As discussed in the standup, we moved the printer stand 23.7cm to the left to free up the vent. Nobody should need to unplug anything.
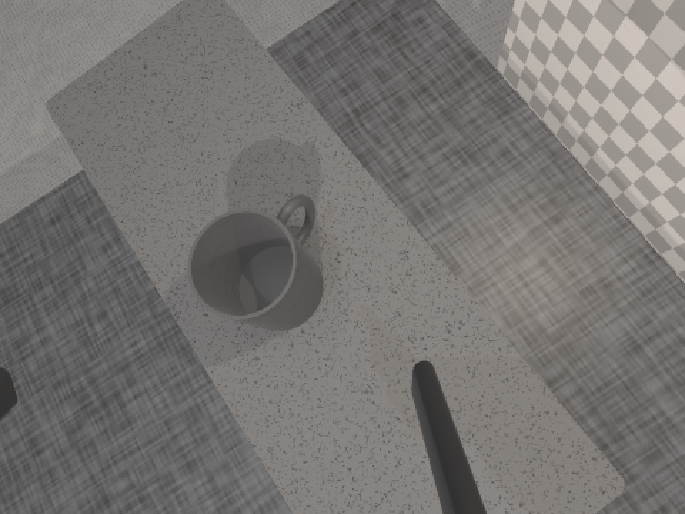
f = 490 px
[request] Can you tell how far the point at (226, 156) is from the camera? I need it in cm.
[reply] 52.6cm
